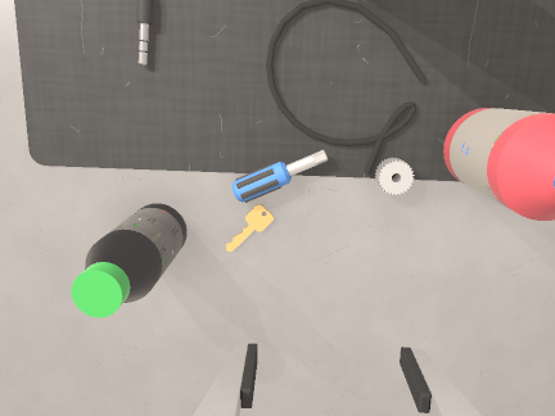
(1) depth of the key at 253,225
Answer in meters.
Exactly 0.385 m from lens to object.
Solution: 0.385 m
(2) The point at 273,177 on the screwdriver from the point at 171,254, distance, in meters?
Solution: 0.096 m
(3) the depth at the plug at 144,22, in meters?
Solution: 0.343 m
